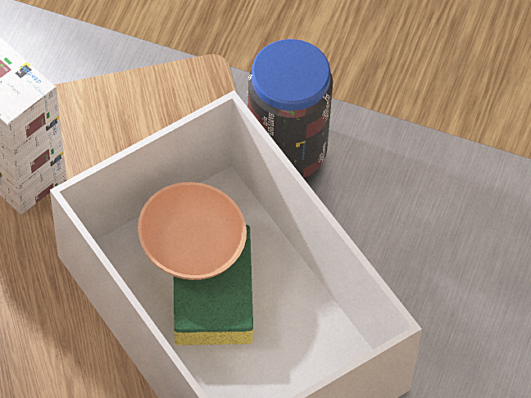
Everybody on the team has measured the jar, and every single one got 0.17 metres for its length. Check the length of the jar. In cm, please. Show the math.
Real size = 17.0 cm (as stated)
No estimate is needed, so the answer is 17.0 cm.
